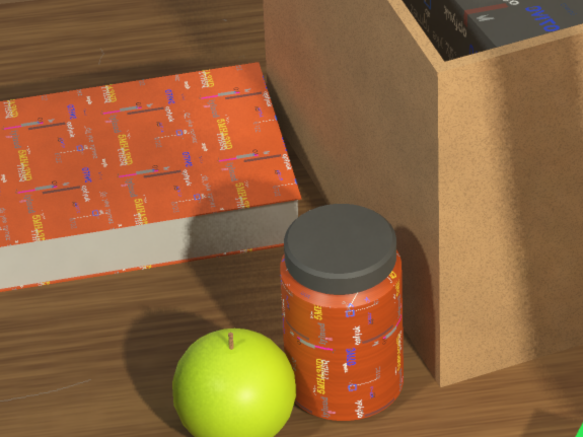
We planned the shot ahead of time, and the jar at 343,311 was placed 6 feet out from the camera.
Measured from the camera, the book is 7 feet away.
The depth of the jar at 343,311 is 6 feet.
